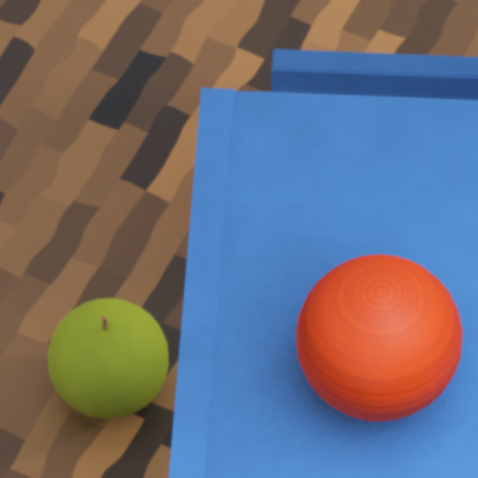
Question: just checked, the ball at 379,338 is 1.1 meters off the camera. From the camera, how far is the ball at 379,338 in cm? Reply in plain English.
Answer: In camera coordinates, the ball at 379,338 has a depth of 110 cm.

